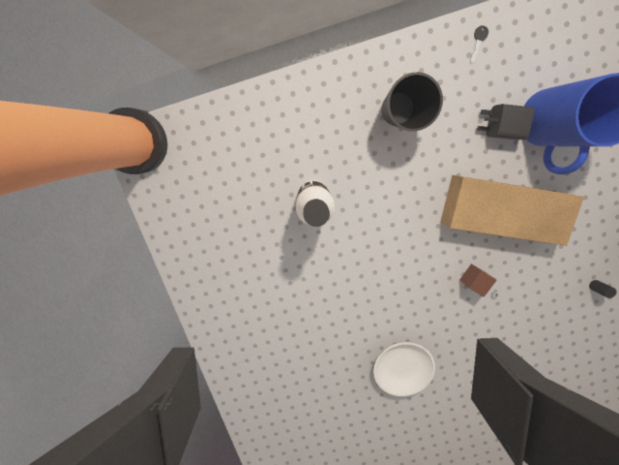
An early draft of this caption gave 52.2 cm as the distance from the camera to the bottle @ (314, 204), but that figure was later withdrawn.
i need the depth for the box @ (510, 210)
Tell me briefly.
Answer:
Roughly 49.2 cm.
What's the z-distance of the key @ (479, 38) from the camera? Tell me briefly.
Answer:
47.1 cm or so.
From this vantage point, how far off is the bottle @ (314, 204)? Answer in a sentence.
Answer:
I'd estimate 38.6 cm.
